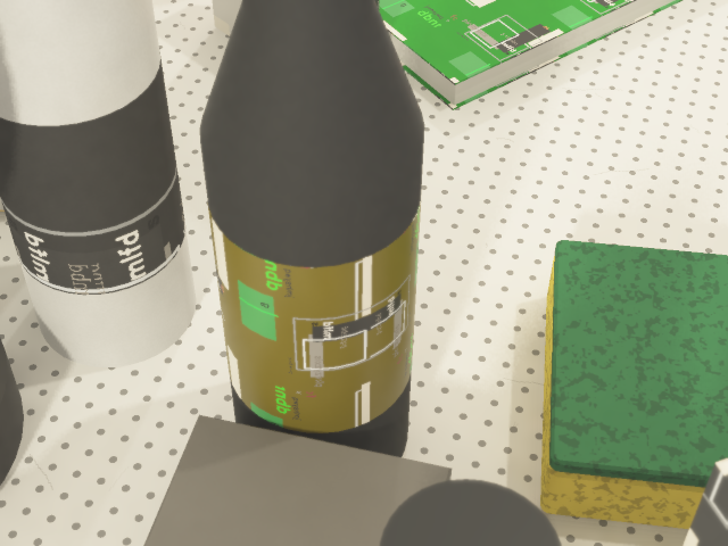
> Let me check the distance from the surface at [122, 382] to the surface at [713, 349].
20.8 cm
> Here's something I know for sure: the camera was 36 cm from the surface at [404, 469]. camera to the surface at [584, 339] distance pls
41.2 cm
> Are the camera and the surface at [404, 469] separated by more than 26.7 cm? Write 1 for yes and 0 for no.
1
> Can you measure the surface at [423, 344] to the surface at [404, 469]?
9.8 cm
